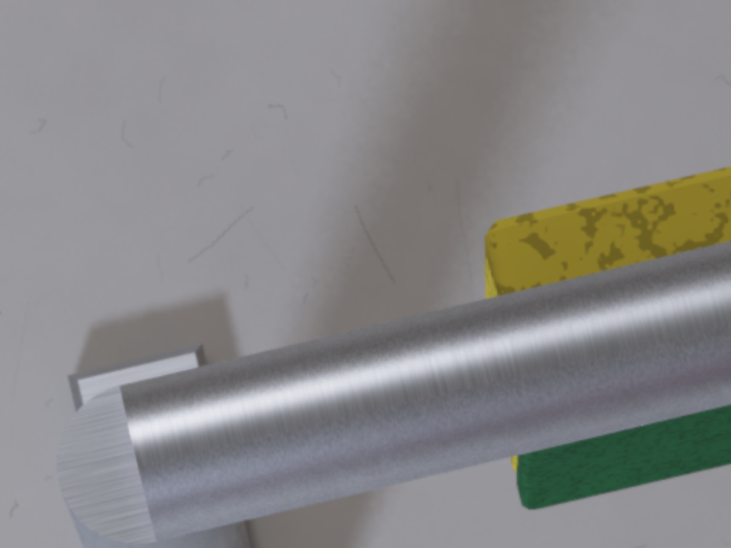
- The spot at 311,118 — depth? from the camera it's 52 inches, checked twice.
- 52 inches
